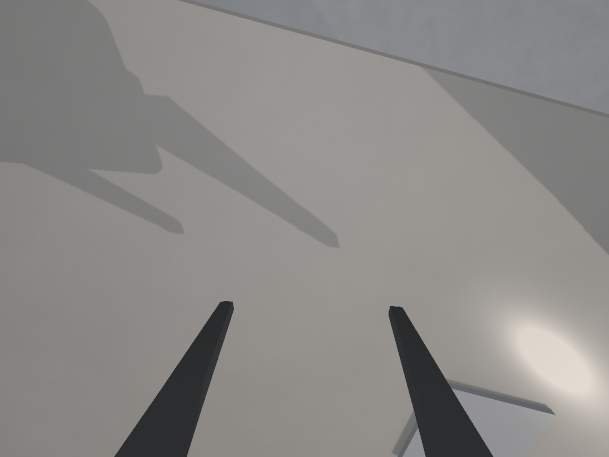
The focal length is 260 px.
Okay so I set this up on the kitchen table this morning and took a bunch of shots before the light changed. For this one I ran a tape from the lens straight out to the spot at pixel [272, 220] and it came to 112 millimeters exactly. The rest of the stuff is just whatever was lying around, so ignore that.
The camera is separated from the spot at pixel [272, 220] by 112 millimeters.
